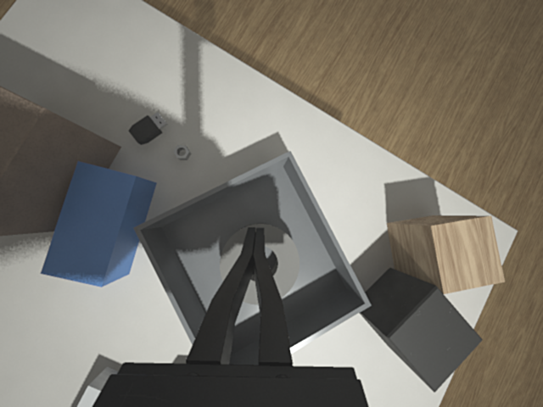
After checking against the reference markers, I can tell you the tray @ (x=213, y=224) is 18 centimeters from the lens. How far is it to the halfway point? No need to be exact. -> Going by the figure you gave, it's 9 centimeters.
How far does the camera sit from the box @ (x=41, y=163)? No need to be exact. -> Depth: 13 centimeters.
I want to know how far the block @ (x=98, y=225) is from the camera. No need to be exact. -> The camera is 15 centimeters from the block @ (x=98, y=225).
